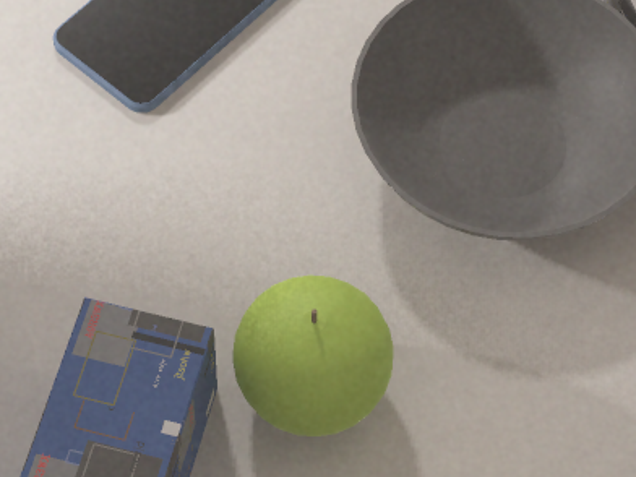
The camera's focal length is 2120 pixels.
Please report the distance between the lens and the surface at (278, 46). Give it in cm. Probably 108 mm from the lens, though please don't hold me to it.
roughly 117.8cm
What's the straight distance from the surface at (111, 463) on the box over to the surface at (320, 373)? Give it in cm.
roughly 10.7cm
